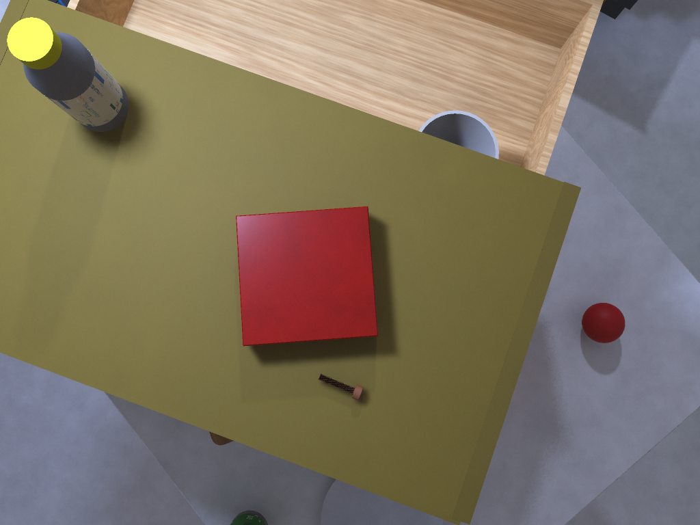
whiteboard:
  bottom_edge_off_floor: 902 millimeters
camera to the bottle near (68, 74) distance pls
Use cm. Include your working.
Physical size: about 4.5 cm
Edge pixels: (48, 98), (87, 49)
Size in pixels = sqrt((87 - 48)^2 + (98 - 49)^2) = 63 px
Focal length: about 640 px
Depth = focal length * physical size / size in pixels = 640 * 4.5 / 63 = 45.7 cm
